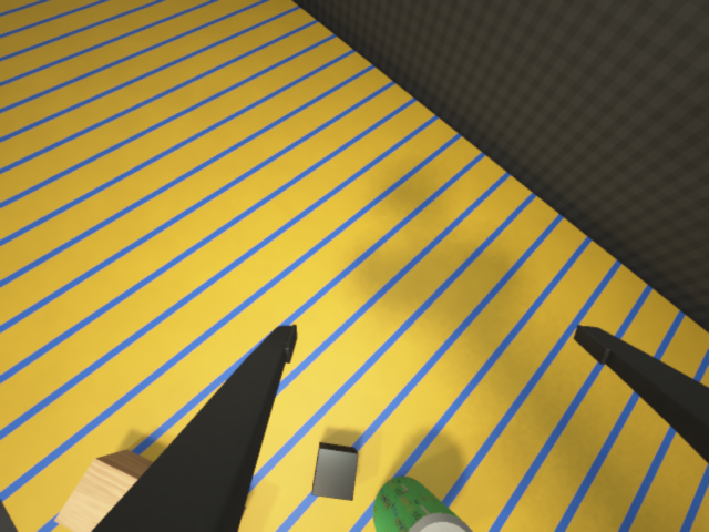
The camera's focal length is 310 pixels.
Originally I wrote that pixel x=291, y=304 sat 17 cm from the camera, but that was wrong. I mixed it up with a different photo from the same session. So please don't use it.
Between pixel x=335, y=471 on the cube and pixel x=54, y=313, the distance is 37 cm.
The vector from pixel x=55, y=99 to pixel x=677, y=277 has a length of 97 cm.
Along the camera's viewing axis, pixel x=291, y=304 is 40 cm out.
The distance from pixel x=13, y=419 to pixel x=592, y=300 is 72 cm.
